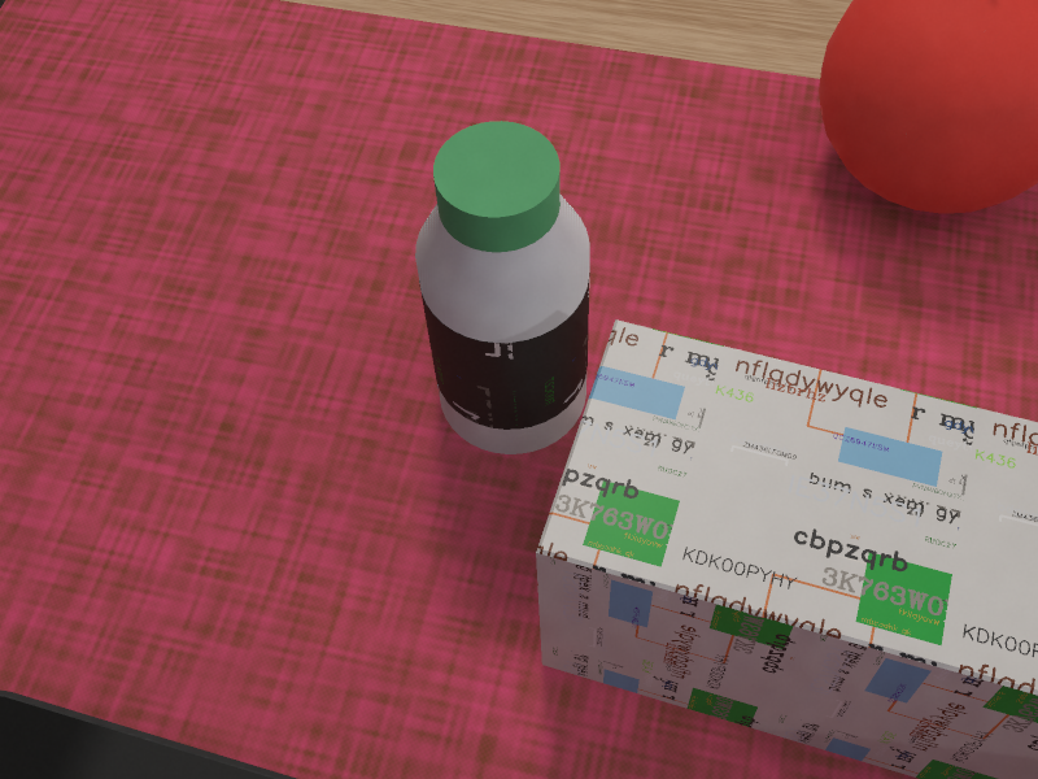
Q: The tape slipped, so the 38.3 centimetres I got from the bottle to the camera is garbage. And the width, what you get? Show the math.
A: Distance from the camera ≈ 31.1 cm
Endpoints: (421, 287), (588, 287)
Apparent size = 588 - 421 = 167 px
Focal length ≈ 1220 px
Actual size = distance from the camera × apparent size / focal length = 31.1 × 167 / 1220 = 4.3 cm
